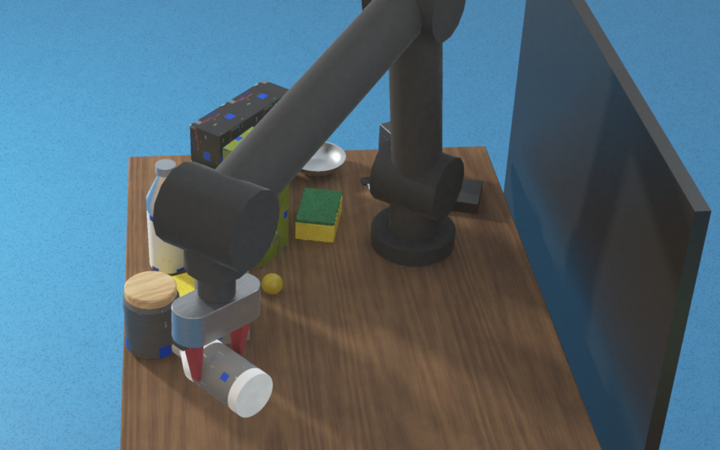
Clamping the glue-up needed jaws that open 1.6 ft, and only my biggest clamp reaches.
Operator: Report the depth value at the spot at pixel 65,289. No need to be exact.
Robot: roughly 11 ft
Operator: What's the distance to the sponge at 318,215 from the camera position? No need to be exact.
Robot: roughly 7 ft
